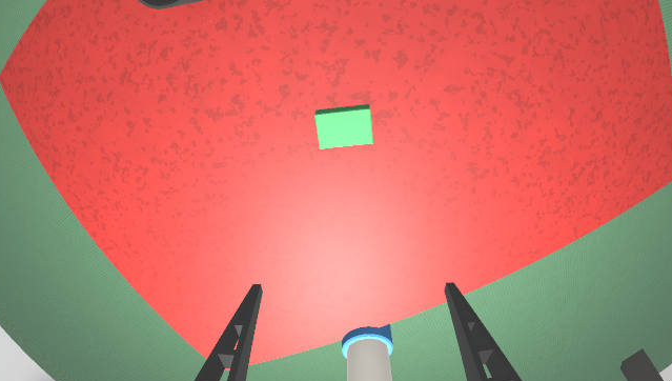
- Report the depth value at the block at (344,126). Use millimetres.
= 356
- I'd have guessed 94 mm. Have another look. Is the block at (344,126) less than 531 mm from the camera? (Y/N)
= Y
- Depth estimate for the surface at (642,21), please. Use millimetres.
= 284
